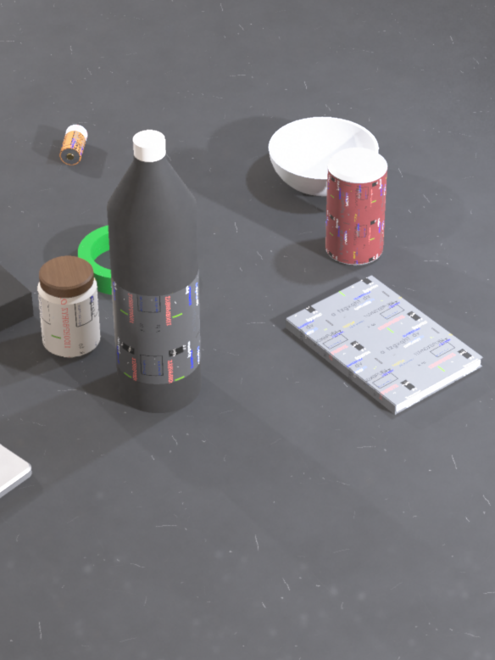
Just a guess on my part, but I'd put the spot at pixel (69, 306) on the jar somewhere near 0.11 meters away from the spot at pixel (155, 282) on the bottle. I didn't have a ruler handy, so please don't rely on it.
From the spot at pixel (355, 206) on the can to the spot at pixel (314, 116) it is 0.33 meters.
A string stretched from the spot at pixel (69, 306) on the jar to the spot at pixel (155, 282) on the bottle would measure 0.16 meters.
